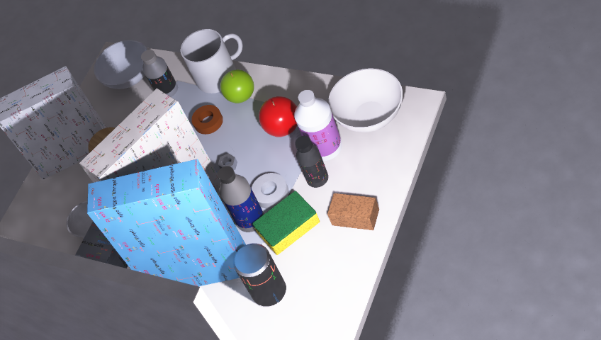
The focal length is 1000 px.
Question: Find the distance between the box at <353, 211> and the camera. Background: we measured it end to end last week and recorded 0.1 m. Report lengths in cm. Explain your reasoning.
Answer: True size ≈ 10.0 cm (your figure)
Endpoints: (329, 208), (377, 214)
Apparent size = √((377 - 329)² + (214 - 208)²) = 48 px
Depth = focal length × true size / apparent size = 1000 × 10.0 / 48 = 208.3 cm
